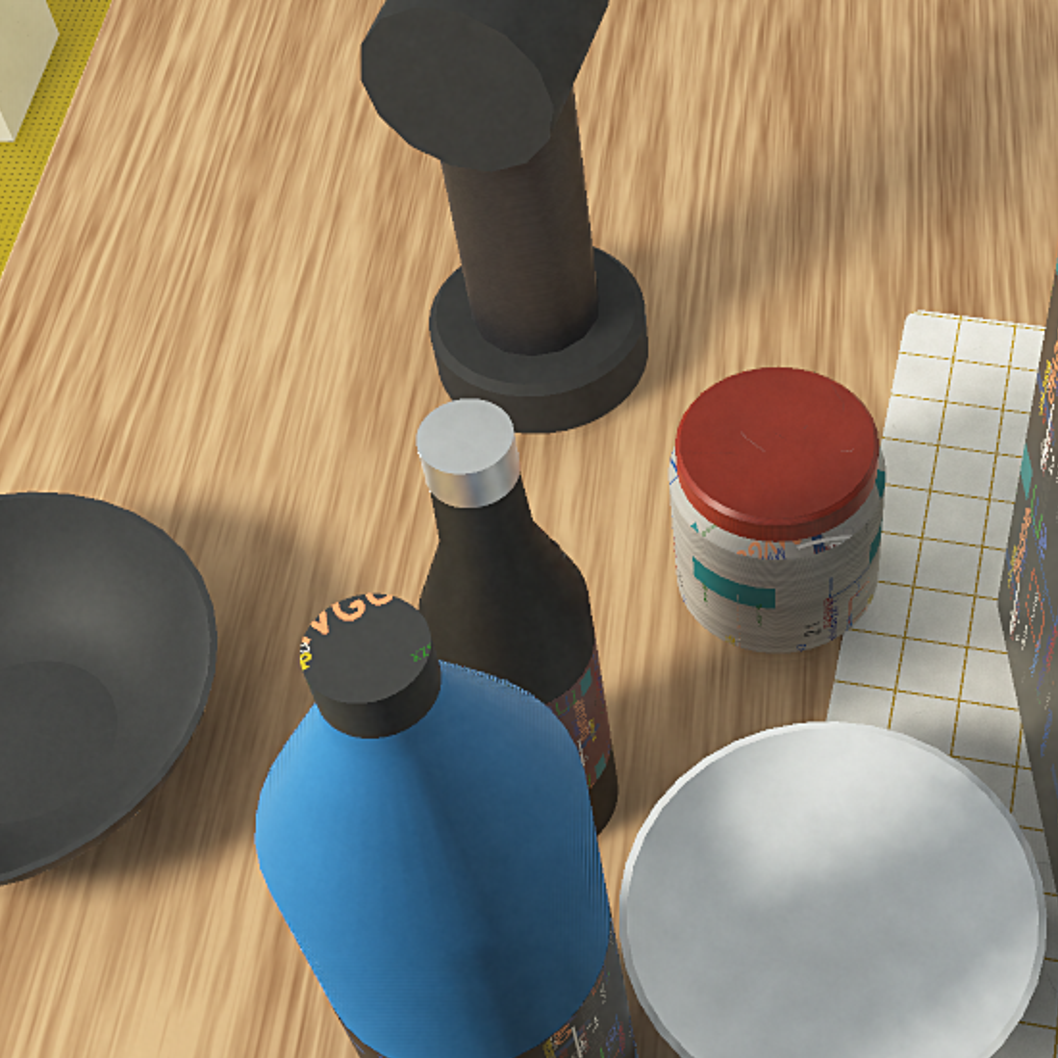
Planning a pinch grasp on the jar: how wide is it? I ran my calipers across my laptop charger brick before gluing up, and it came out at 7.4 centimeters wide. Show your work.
Depth ≈ 72.4 cm
Edges: (672, 510), (881, 510)
Size in the image = 881 - 672 = 209 px
Focal length ≈ 1780 px
Physical size = depth * size in the image / focal length = 72.4 * 209 / 1780 = 8.5 cm
